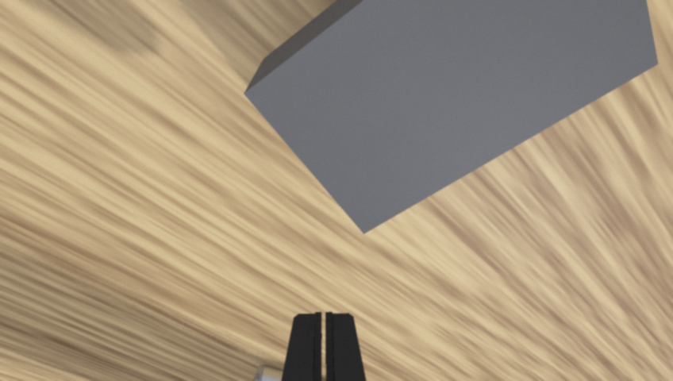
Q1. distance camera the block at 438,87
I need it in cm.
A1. Roughly 9.9 cm

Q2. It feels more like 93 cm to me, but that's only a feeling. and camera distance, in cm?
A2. Roughly 9.9 cm

